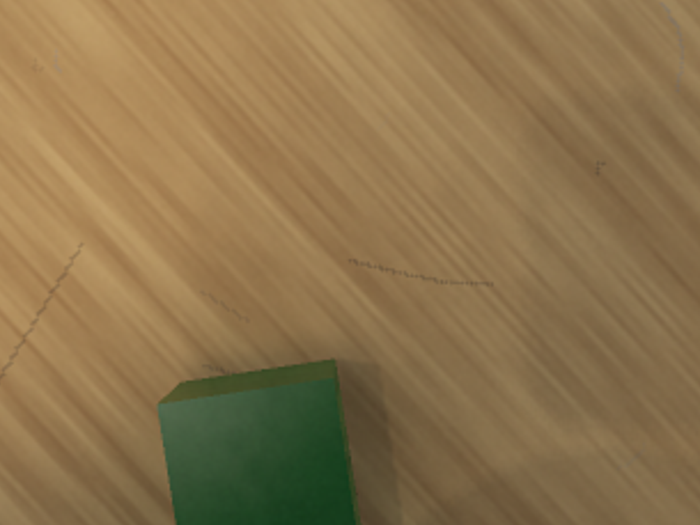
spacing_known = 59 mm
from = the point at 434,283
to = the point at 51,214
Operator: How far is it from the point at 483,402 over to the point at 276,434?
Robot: ~36 mm
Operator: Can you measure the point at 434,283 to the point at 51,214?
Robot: 59 mm
